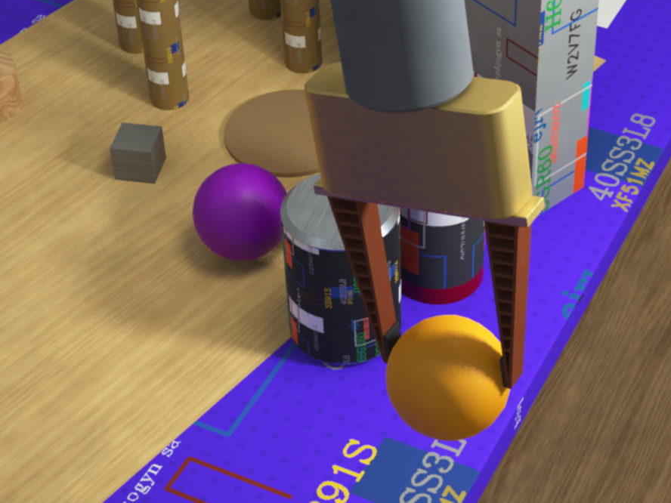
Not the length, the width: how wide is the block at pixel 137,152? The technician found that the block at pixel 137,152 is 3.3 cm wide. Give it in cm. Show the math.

Physical size ≈ 3.3 cm (given)
No estimate is needed, so the answer is 3.3 cm.
